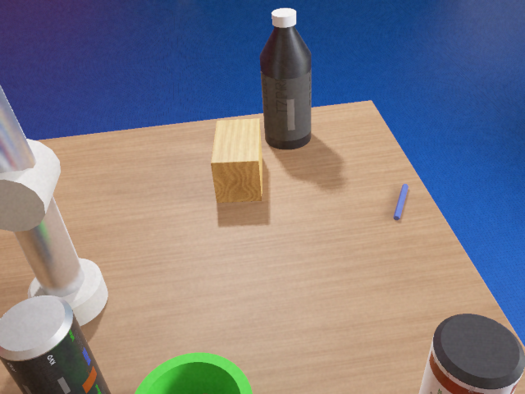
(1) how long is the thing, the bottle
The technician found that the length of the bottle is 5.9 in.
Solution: The true length of the bottle, not its pixel size, is 5.9 in.
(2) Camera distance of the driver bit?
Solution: The camera is separated from the driver bit by 19.3 in.
